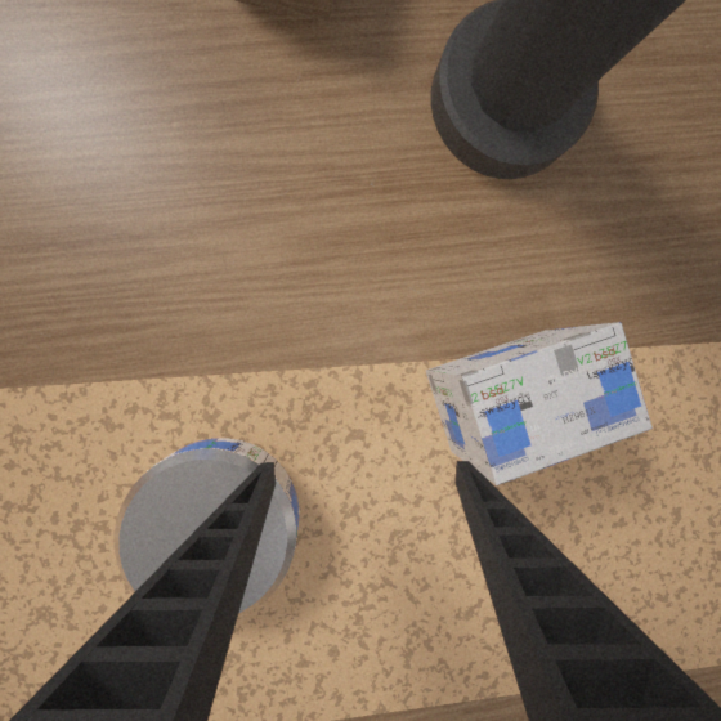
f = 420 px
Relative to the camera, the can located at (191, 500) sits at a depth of 19.4 cm.
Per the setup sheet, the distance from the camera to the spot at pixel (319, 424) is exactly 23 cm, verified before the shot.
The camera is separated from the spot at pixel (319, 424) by 23 cm.
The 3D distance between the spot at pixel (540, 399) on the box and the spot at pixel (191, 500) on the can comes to 16.1 cm.
